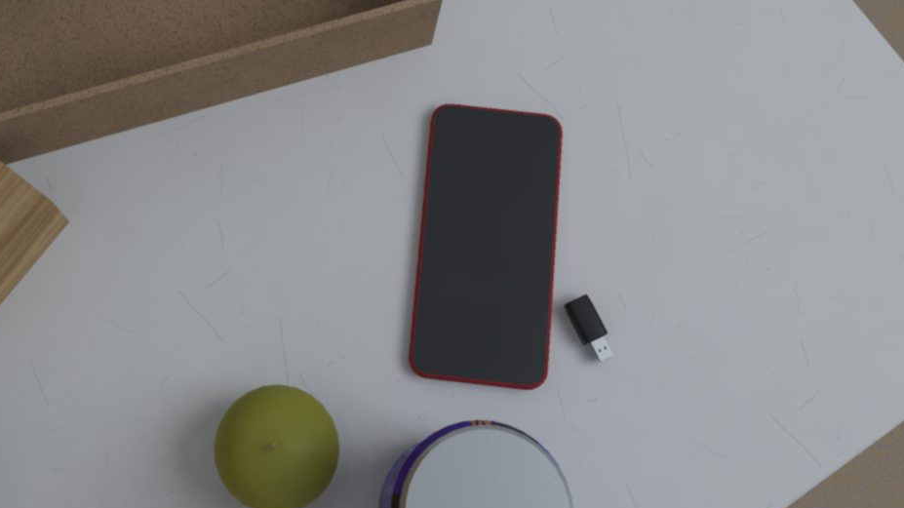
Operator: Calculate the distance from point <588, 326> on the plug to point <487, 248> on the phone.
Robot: About 71 mm.
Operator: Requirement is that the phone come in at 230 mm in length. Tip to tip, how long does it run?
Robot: Maybe 160 mm.
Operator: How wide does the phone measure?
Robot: Something like 78 mm.
